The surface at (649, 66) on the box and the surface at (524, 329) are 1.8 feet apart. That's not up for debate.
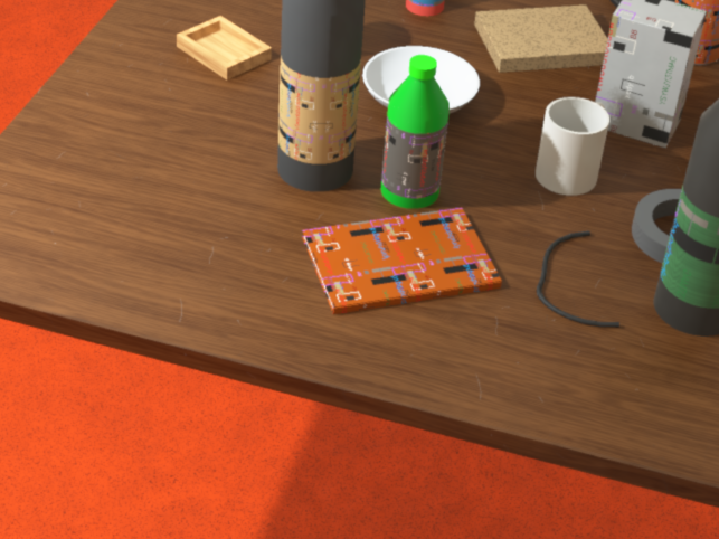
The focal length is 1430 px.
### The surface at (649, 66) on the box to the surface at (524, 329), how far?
1.8 feet

